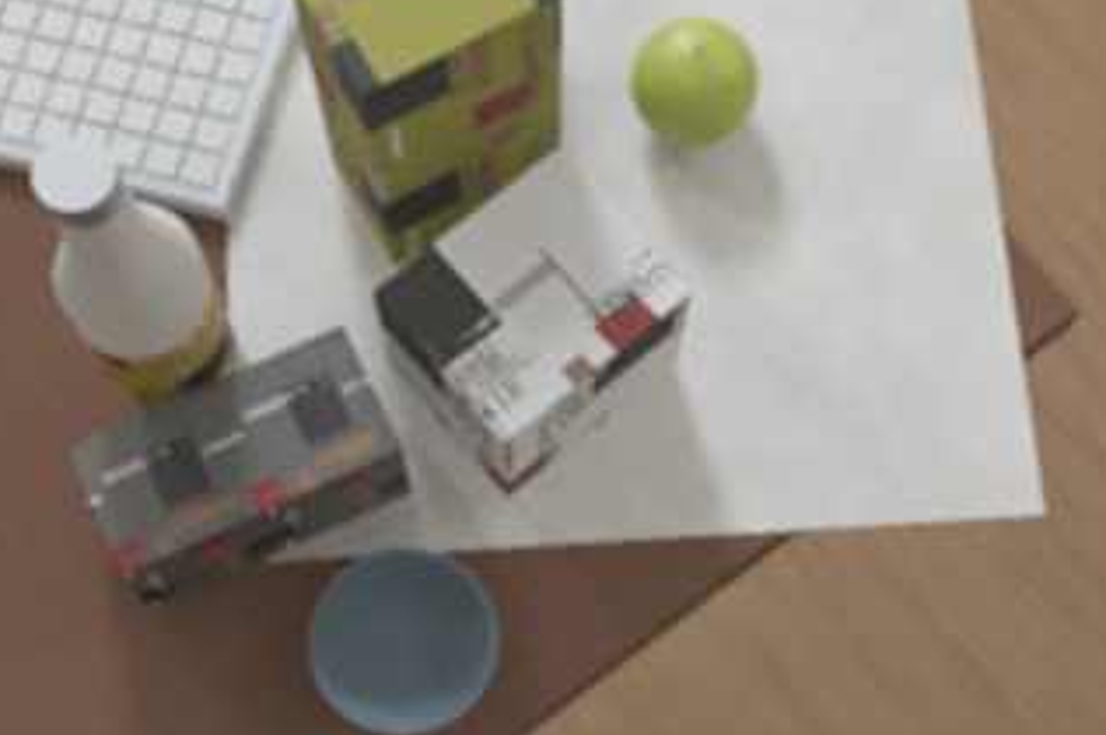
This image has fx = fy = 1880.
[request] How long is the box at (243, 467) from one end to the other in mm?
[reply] 128
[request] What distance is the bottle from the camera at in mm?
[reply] 737
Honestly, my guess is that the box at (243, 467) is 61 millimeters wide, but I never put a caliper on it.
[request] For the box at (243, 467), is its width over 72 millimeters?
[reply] yes
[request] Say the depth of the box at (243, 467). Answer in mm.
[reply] 813
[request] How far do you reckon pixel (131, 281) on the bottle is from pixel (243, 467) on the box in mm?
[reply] 111
